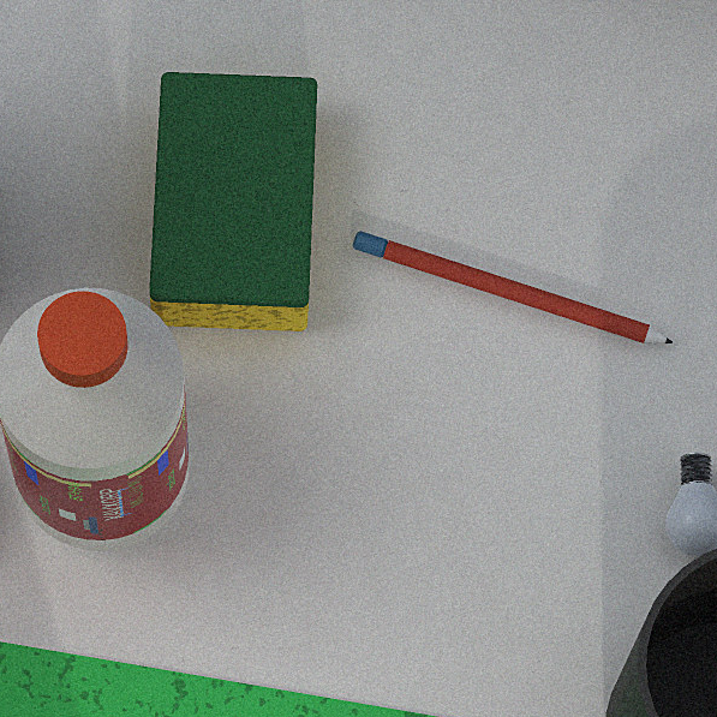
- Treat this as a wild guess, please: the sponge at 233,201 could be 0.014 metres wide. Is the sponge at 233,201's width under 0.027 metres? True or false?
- false
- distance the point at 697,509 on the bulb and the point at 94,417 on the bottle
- roughly 0.241 metres
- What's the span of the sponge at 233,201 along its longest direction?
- roughly 0.098 metres
